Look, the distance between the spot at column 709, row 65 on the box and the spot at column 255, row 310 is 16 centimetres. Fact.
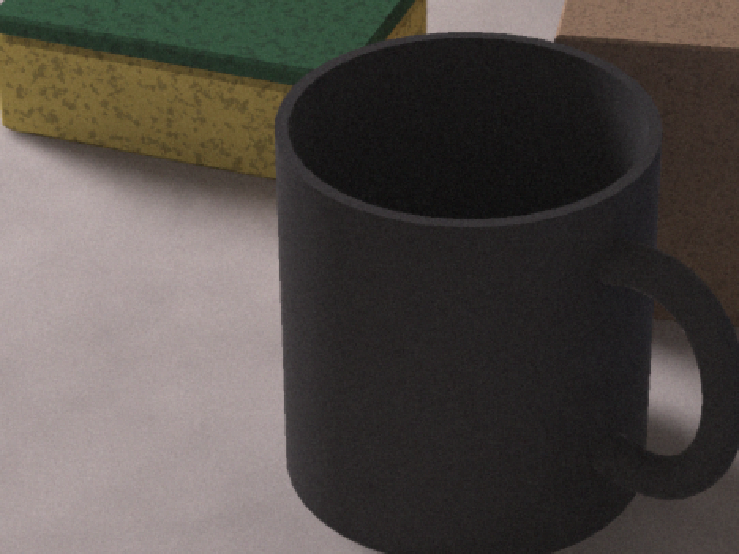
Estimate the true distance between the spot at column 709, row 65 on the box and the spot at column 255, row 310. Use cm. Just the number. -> 16
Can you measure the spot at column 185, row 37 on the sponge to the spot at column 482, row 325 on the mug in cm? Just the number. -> 23.6
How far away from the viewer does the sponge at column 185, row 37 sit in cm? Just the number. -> 94.4
